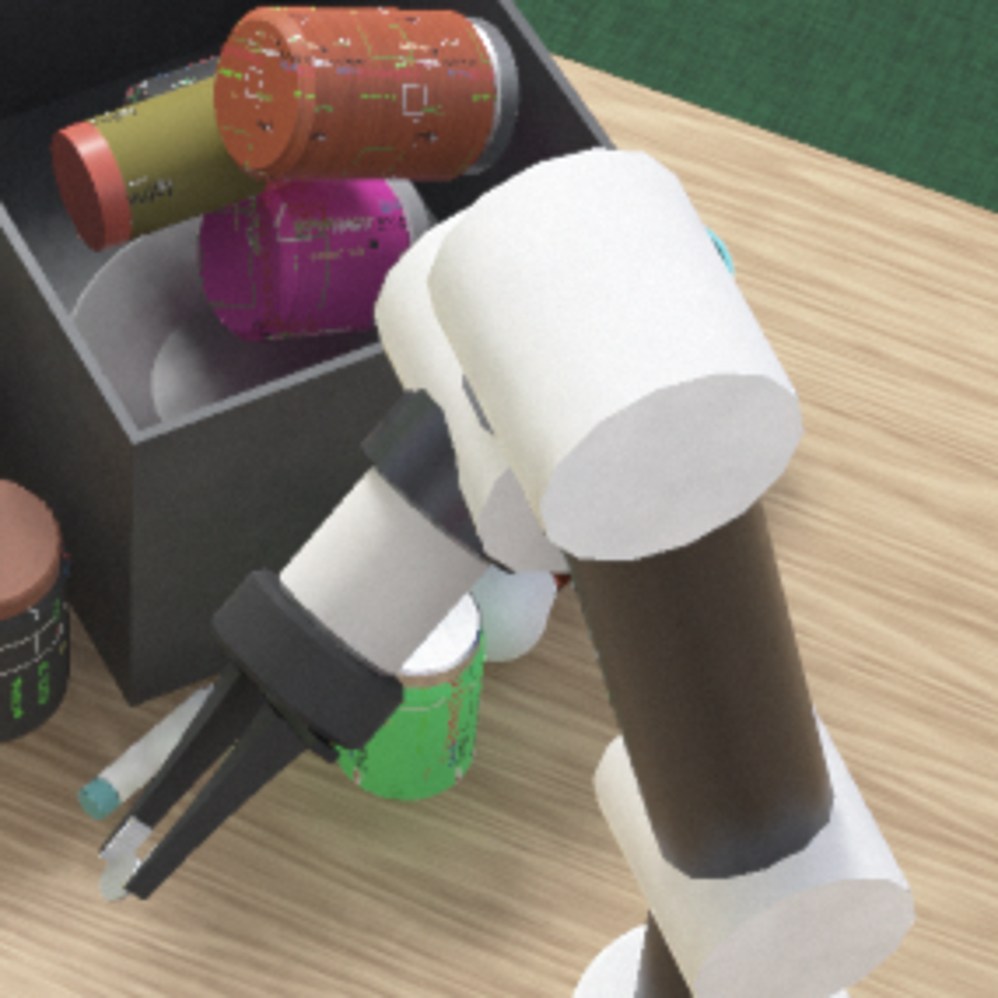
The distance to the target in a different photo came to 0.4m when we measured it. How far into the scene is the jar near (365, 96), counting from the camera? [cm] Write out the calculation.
Physical span: about 8.4 cm
Edge pixels: (365, 12), (365, 180)
Apparent span = 180 - 12 = 168 px
Focal length: about 4920 px
Distance from the camera = focal length * physical span / apparent span = 4920 * 8.4 / 168 = 246.0 cm
